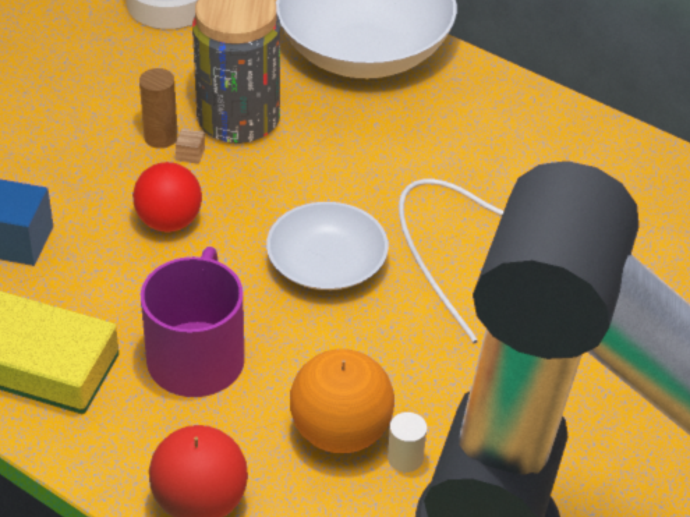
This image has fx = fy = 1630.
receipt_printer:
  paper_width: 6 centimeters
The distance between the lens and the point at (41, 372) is 130 centimeters.
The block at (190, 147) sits 151 centimeters from the camera.
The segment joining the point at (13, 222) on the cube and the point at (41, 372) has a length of 16 centimeters.
